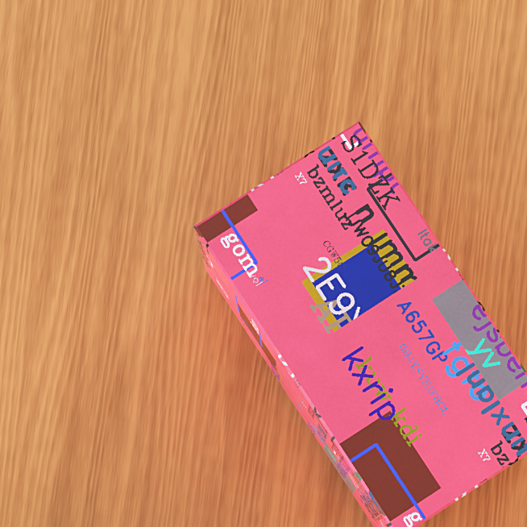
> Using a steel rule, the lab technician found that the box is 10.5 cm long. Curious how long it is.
10.5 cm
